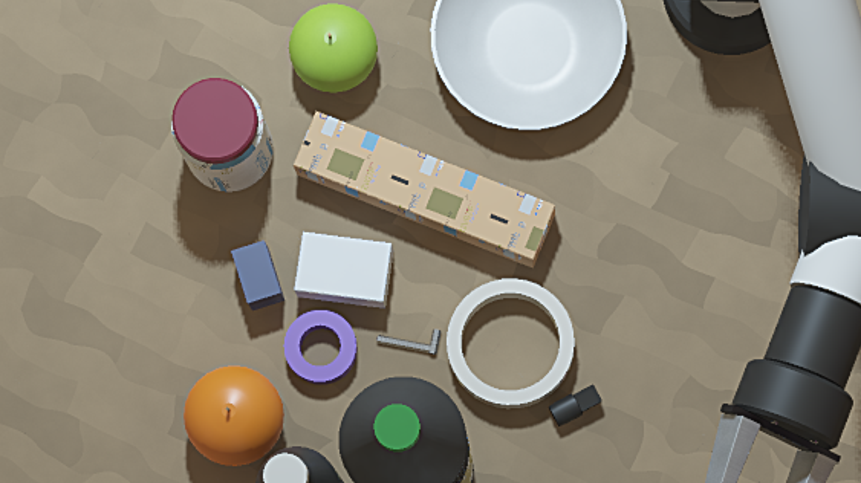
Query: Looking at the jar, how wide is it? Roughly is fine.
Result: around 7 cm
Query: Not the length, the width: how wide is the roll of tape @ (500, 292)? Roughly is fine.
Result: around 10 cm
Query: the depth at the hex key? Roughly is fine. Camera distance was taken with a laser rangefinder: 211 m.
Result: 211 m can't be right. It looks like about 211 cm.
